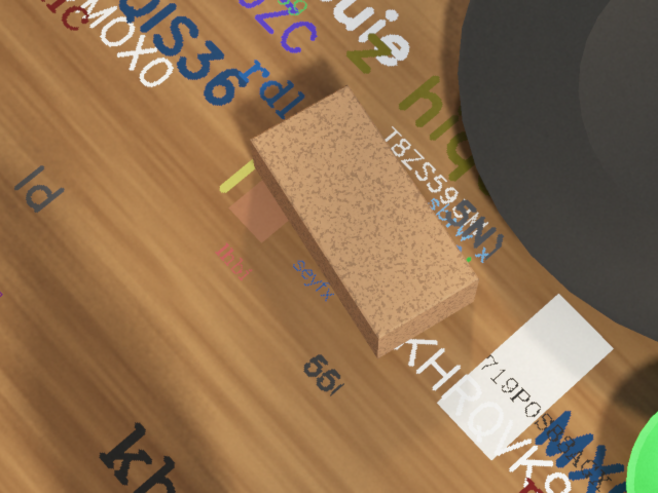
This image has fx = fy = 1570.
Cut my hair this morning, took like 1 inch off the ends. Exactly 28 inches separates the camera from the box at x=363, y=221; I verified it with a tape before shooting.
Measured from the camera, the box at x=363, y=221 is 28 inches away.
